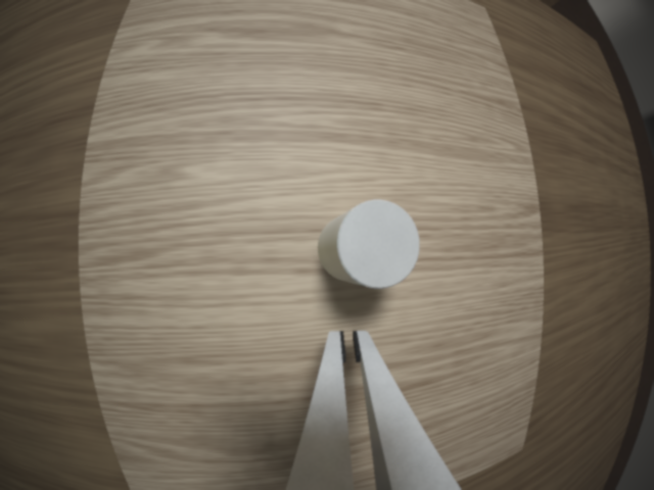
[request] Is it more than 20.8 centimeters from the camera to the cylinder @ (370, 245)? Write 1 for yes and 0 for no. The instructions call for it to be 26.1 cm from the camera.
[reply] 0
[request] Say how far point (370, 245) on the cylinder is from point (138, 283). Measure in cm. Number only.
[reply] 12.2
